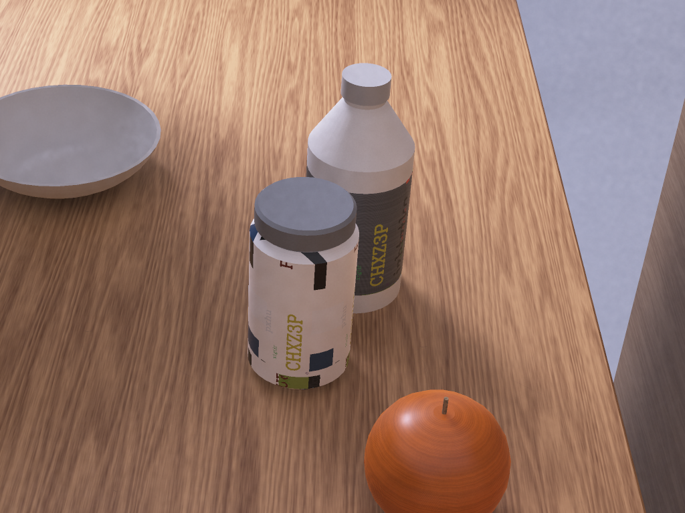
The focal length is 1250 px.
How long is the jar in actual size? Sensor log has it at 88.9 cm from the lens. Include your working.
Distance from the camera = 88.9 cm, as given
Edge pixels: (300, 389), (305, 177)
Size in the image = √((305 − 300)² + (389 − 177)²) = 212 px
Real size = distance from the camera × size in the image ÷ focal length = 88.9 × 212 ÷ 1250 = 15.1 cm
